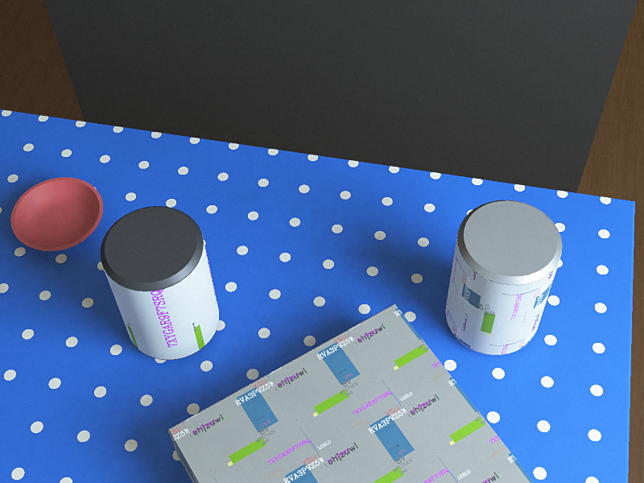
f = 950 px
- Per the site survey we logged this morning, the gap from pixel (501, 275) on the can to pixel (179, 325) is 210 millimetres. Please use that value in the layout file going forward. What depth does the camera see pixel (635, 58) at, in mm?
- 1940 millimetres.
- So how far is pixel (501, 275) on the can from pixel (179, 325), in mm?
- 210 millimetres.
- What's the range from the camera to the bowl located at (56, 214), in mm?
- 728 millimetres.
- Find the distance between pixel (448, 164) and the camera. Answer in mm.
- 1186 millimetres.
